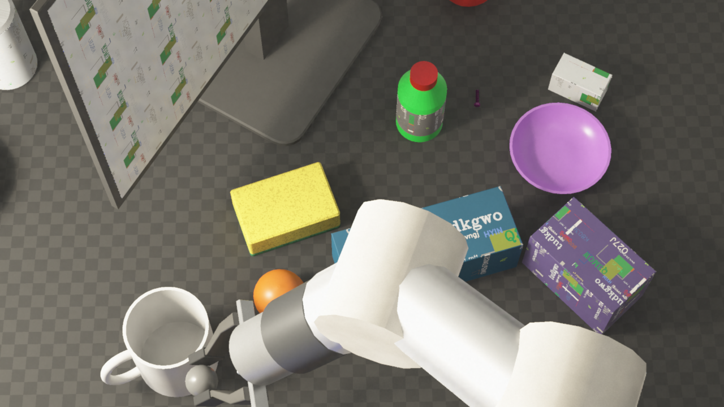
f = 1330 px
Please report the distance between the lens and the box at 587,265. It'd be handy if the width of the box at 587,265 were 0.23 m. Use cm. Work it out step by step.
Real span ≈ 12.5 cm
Endpoints: (544, 224), (631, 306)
Apparent span = √((631 - 544)² + (306 - 224)²) = 120 px
Depth = focal length × real span / apparent span = 1330 × 12.5 / 120 = 138.5 cm
